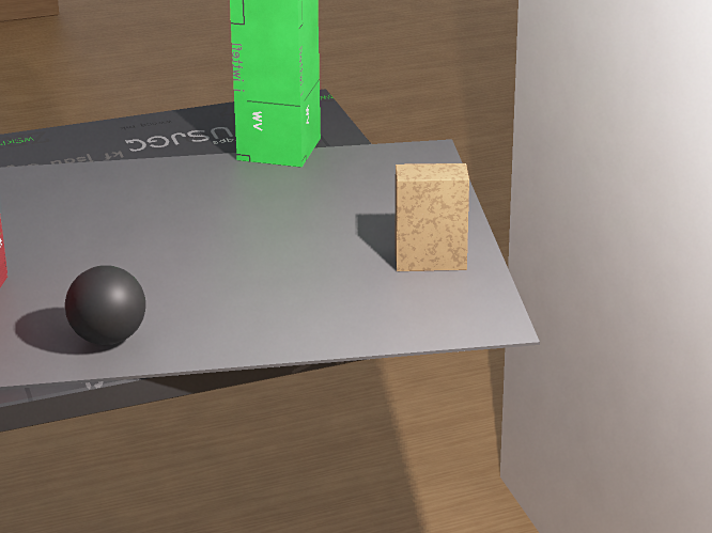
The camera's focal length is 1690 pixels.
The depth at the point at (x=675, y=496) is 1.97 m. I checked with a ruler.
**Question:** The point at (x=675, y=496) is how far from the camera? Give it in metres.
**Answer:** 1.97 m

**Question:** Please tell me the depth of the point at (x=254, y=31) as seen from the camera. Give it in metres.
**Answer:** About 1.84 m

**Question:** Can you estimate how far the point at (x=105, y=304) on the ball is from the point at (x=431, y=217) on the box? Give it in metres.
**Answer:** About 0.34 m

